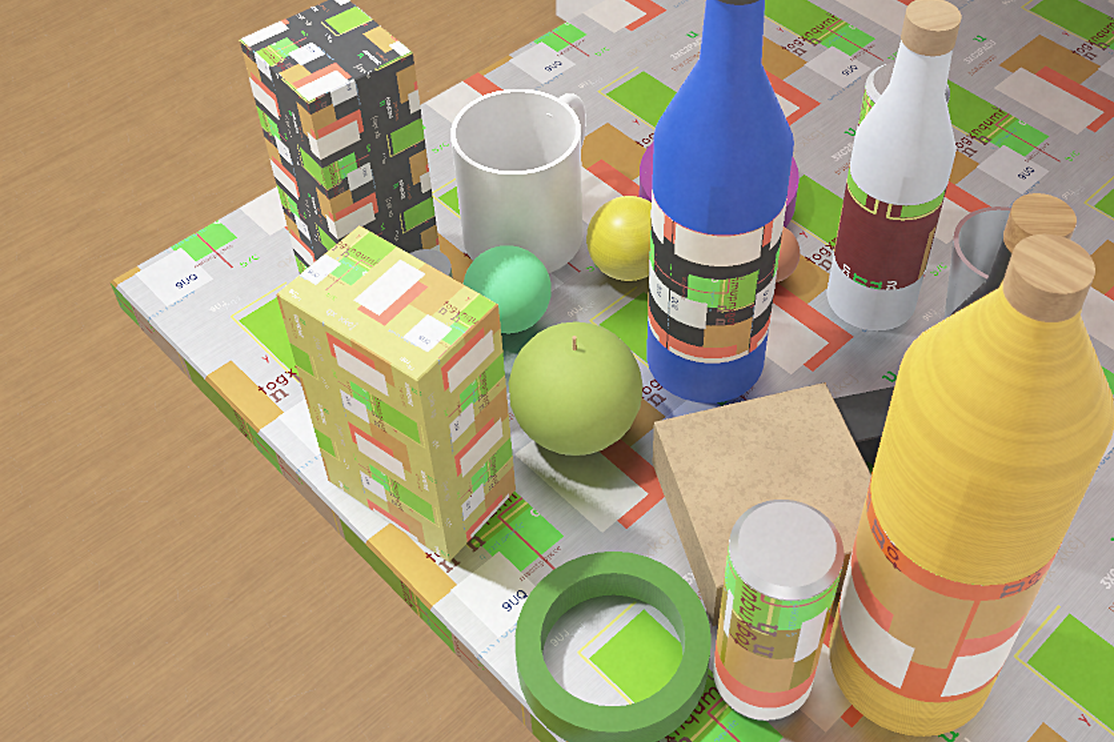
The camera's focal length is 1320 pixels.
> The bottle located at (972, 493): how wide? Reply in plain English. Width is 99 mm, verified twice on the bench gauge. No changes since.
Using the given value, 99 mm.
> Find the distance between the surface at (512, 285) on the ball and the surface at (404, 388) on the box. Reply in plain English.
231 mm
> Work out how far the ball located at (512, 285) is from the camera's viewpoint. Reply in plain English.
Depth: 978 mm.
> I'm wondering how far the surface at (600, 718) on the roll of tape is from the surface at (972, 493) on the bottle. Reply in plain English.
292 mm
